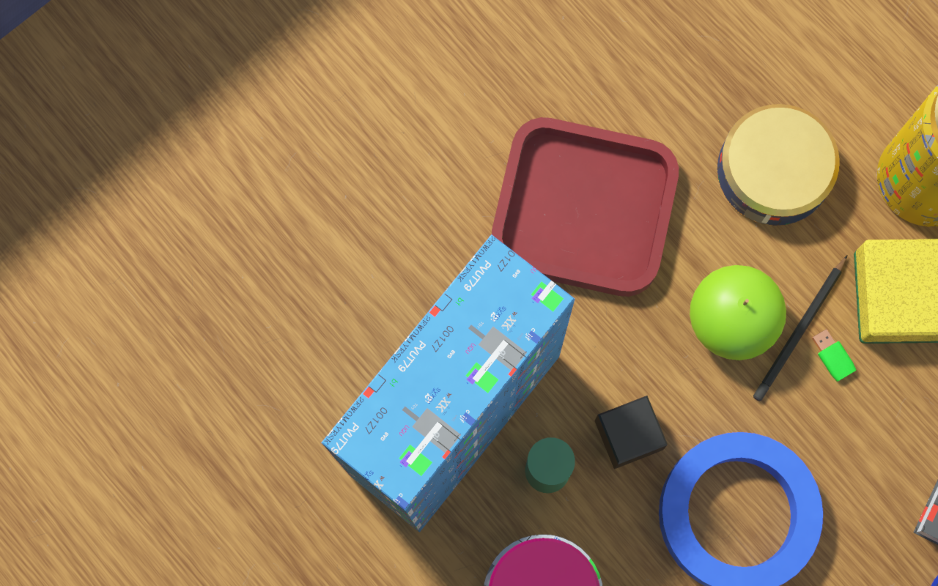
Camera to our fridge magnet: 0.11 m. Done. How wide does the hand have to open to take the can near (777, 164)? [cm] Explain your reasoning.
Distance ≈ 116.2 cm
Endpoints: (725, 138), (830, 191)
Size in pixels = sqrt((830 - 725)^2 + (191 - 138)^2) = 118 px
Focal length ≈ 1610 px
Real size = distance * size in pixels / focal length = 116.2 * 118 / 1610 = 8.5 cm
